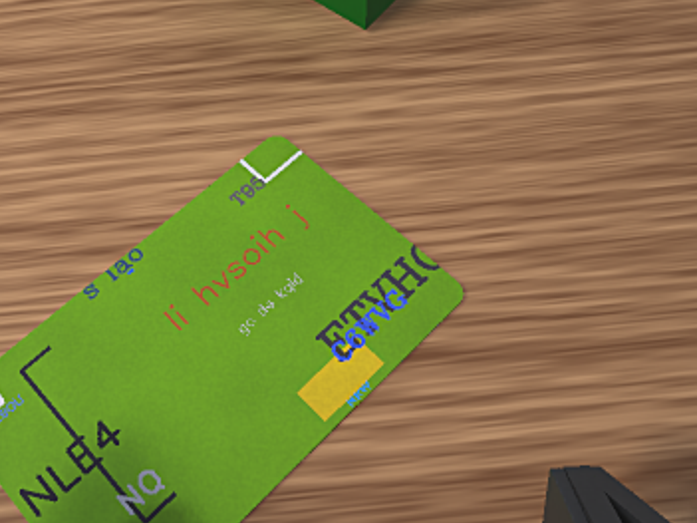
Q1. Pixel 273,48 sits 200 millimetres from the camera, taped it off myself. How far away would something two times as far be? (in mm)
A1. That comes to 400 millimetres.

